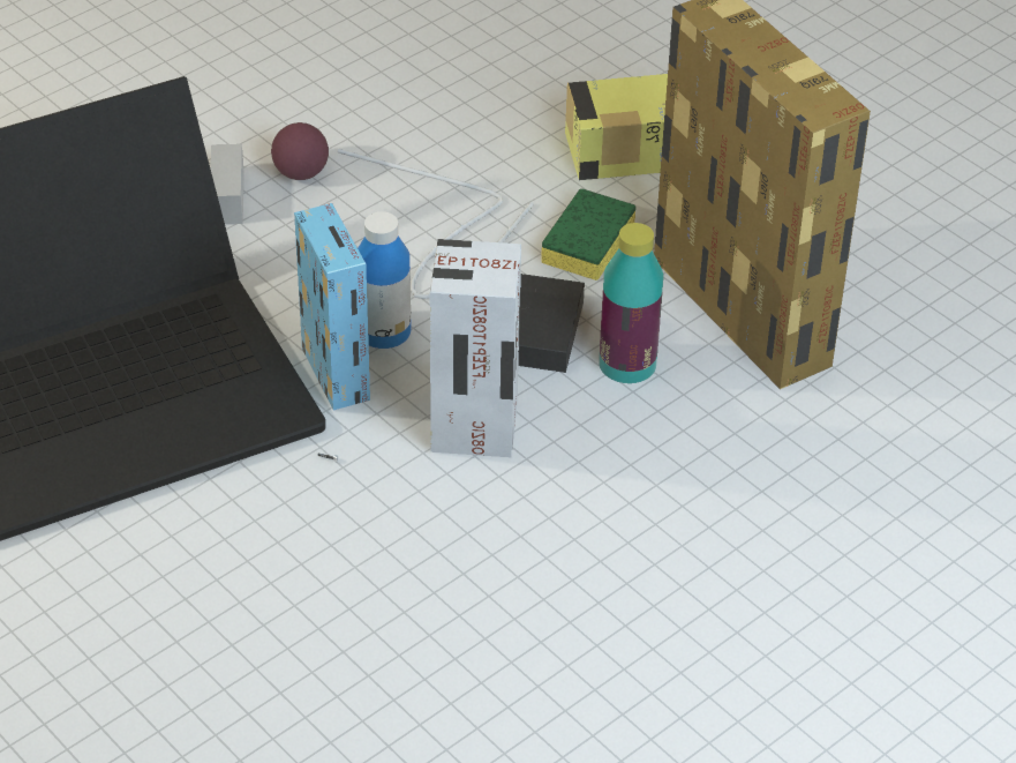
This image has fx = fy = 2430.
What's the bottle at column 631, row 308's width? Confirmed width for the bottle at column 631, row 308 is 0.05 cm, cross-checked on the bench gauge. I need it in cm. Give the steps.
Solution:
0.05 cm can't be right, so I'll go by the picture.
Distance from the camera: about 214.2 cm
Edges: (602, 301), (660, 305)
Size in the image = sqrt((660 - 602)^2 + (305 - 301)^2) = 58 px
True size = distance from the camera * size in the image / focal length = 214.2 * 58 / 2430 = 5.1 cm
